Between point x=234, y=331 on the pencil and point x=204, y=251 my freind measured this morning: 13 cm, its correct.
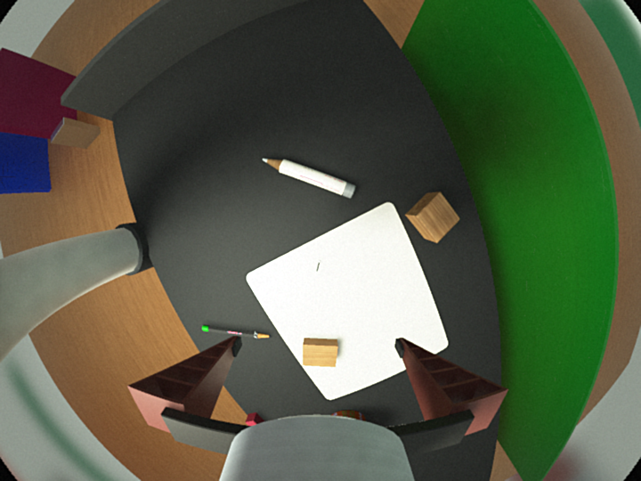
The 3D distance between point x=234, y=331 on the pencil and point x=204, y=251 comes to 13 cm.
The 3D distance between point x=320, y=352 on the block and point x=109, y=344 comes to 195 cm.
